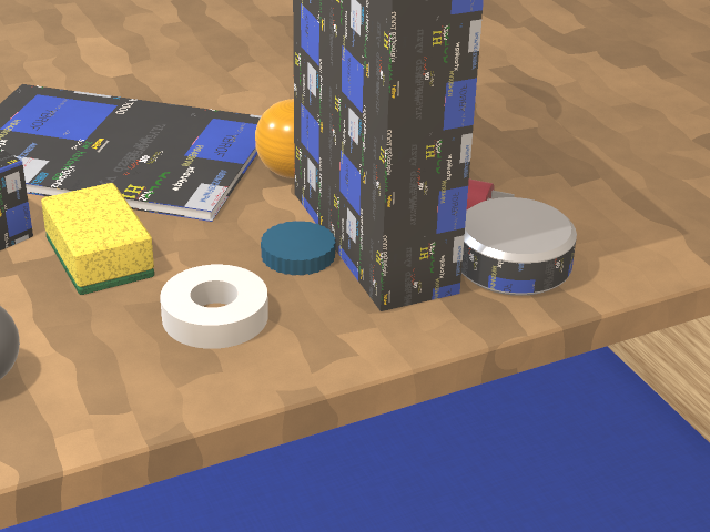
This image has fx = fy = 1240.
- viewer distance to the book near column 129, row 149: 102.3 cm
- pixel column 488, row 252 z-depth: 86 cm
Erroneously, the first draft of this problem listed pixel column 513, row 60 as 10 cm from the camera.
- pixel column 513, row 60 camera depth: 120.9 cm
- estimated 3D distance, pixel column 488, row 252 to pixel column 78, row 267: 28.2 cm
